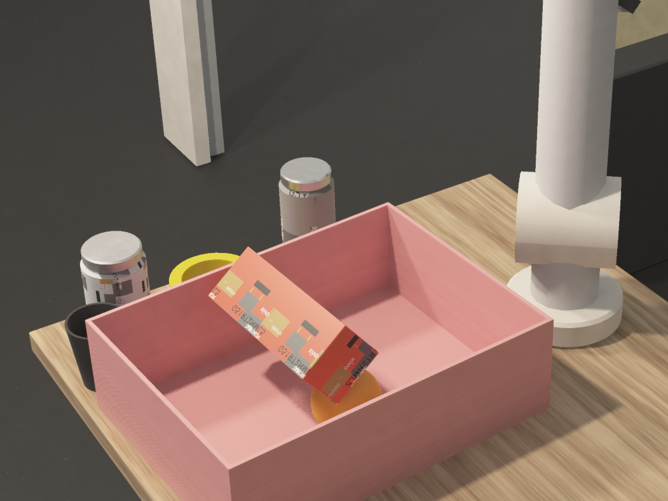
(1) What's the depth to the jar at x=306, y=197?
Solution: 1.86 meters
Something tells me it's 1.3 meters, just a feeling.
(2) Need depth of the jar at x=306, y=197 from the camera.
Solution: 1.86 meters
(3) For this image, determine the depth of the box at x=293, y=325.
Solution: 1.6 meters
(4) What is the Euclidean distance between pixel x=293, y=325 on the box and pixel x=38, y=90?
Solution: 2.37 meters
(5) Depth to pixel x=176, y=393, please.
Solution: 1.74 meters
